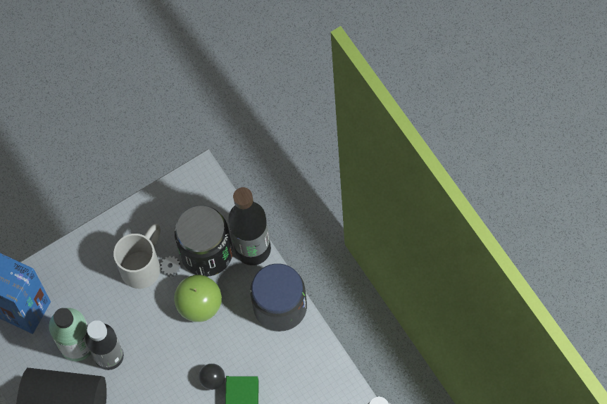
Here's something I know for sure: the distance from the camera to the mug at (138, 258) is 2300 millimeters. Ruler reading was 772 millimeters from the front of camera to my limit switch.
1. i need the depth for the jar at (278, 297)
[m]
2.2 m
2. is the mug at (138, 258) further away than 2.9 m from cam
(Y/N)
N
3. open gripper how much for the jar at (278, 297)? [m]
0.06 m
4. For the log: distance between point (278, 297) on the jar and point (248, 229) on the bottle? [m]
0.09 m
